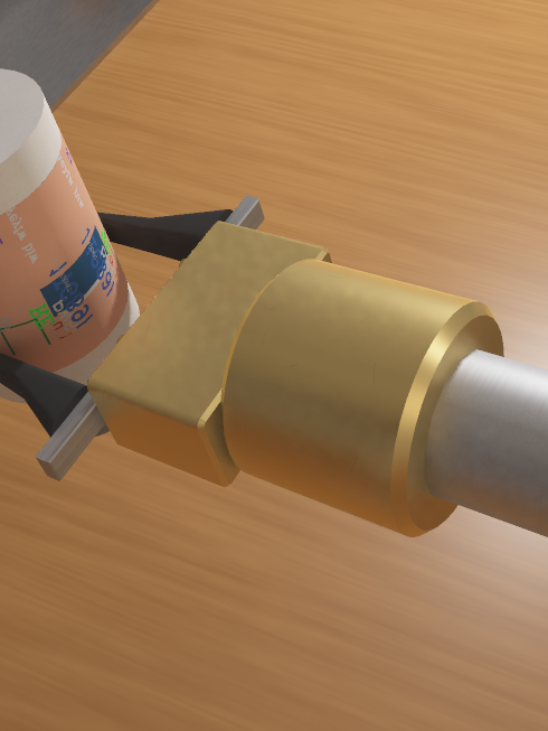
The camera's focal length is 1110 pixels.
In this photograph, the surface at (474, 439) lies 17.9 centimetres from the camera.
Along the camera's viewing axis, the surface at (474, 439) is 17.9 centimetres out.
